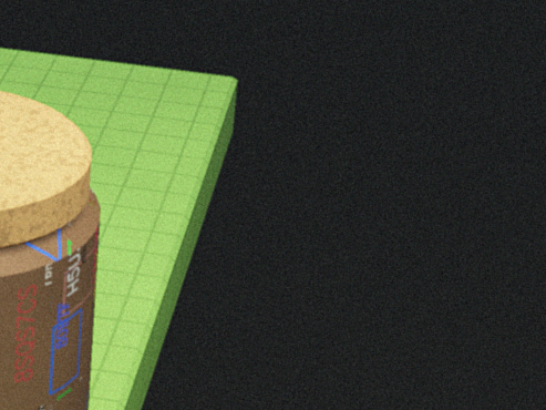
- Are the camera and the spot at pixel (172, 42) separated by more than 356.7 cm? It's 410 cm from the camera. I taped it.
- Yep
